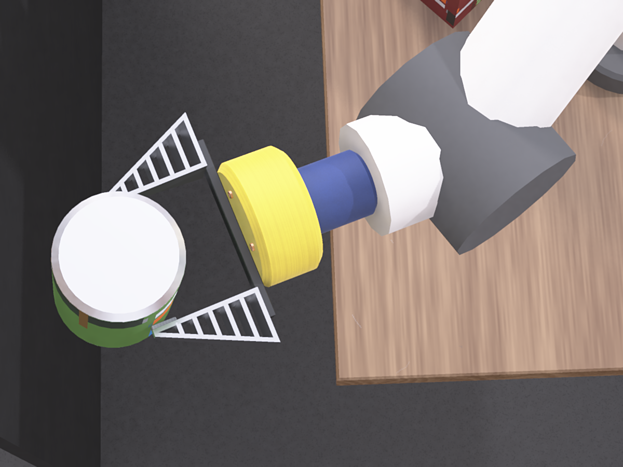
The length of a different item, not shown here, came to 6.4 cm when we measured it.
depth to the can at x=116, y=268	74.9 cm
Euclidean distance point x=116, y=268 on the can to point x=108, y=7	146.8 cm
